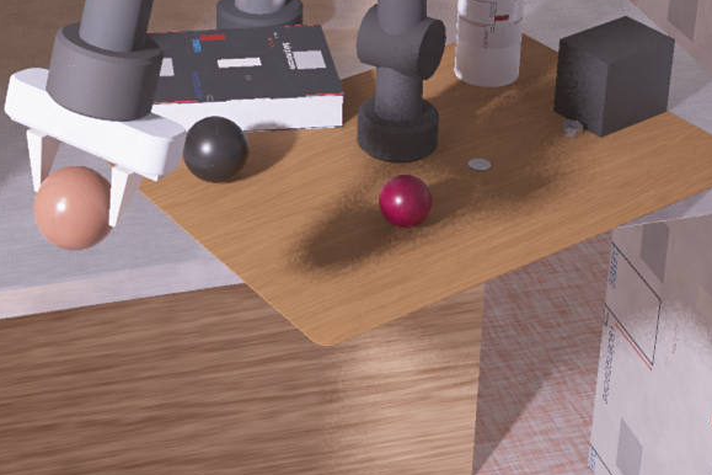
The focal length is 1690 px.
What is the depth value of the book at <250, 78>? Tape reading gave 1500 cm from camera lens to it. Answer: That 1500 cm doesn't fit this picture. I'd estimate 1538 mm.
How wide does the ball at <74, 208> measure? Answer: 49 mm
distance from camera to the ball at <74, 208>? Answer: 1062 mm
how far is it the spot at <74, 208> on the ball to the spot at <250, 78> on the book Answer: 499 mm
